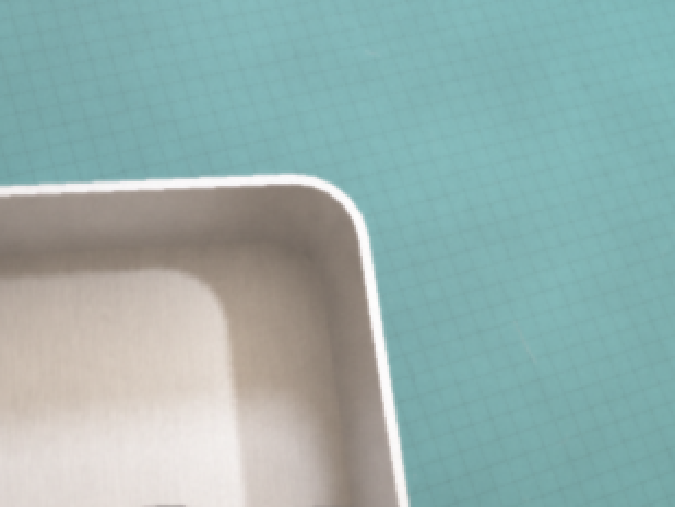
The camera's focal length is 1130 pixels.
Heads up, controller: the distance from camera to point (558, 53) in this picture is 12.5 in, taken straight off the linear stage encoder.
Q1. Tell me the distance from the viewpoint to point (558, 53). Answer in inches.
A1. 12.5 in

